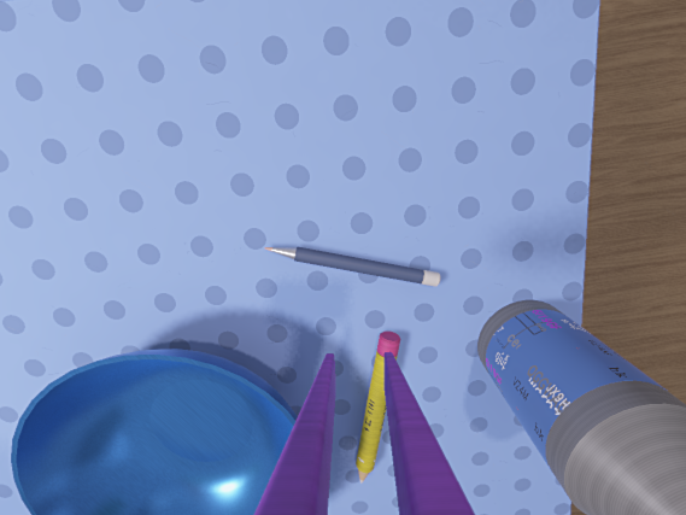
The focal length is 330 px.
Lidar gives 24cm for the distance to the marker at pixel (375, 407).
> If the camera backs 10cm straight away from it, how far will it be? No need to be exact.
34cm
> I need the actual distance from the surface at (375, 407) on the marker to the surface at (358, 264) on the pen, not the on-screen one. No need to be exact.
Approximately 11cm
